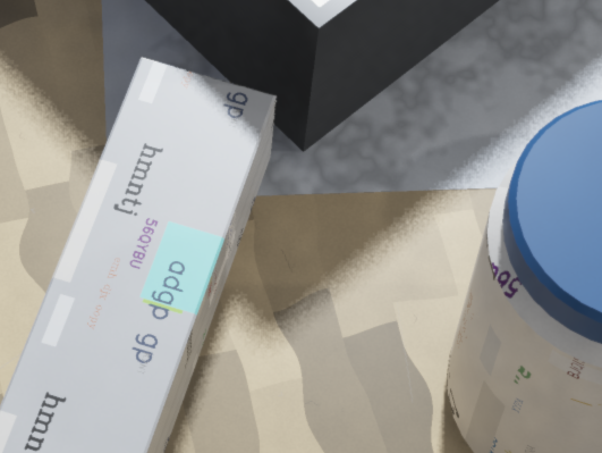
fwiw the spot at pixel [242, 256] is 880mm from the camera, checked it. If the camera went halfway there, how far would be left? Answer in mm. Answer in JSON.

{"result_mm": 440}

